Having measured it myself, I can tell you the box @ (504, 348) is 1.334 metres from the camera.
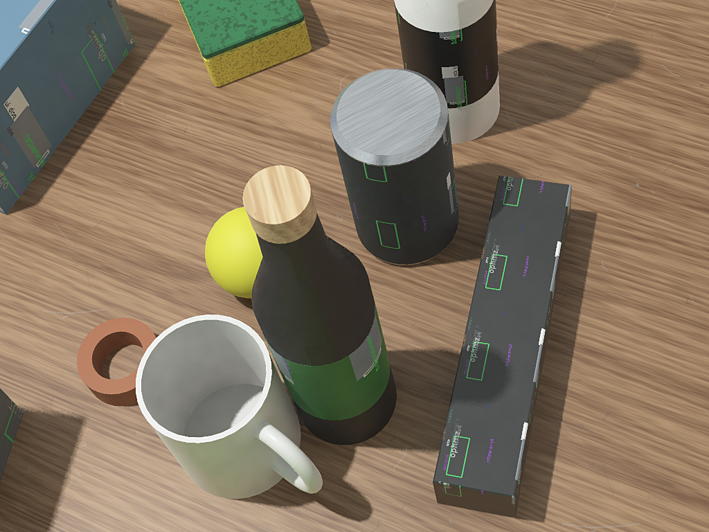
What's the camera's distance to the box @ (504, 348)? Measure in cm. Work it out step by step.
Distance = 133.4 cm (from the question)
Answer: 133.4 cm
